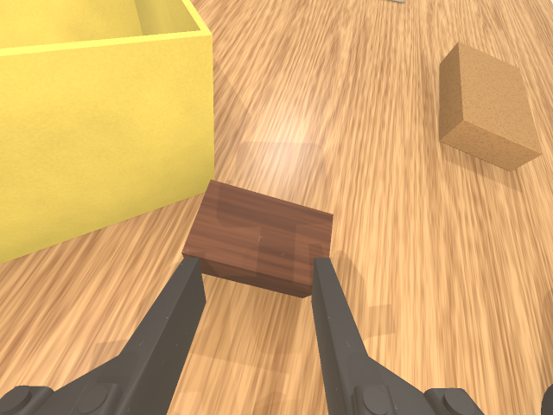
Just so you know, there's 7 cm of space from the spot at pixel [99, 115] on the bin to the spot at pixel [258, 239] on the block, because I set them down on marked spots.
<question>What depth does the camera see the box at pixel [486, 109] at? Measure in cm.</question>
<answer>The camera is 20.6 cm from the box at pixel [486, 109].</answer>
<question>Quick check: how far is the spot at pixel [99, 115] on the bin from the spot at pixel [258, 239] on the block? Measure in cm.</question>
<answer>I get 7 cm.</answer>
